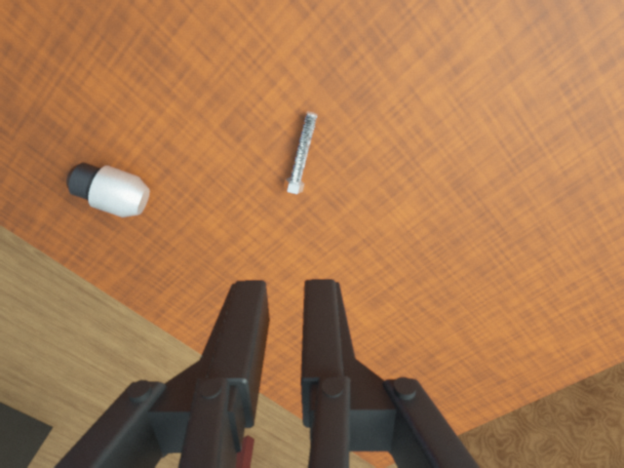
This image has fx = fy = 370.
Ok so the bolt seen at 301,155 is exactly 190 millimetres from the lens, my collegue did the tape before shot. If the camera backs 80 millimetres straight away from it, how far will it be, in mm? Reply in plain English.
That comes to 270 millimetres.
